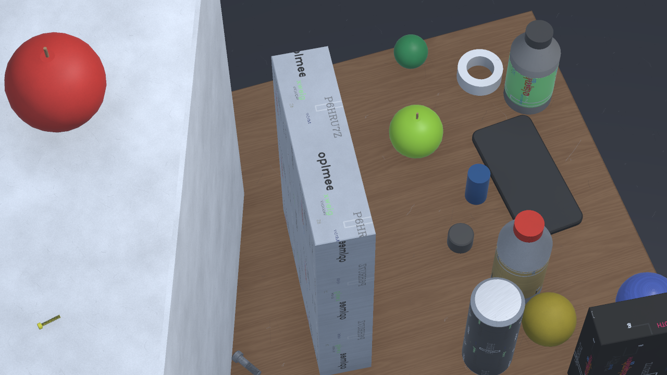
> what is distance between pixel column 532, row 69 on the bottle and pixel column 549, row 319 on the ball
My estimate is 286mm.
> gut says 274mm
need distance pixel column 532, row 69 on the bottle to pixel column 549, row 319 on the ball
I'd say 286mm.
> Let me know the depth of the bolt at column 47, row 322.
I'd estimate 1054mm.
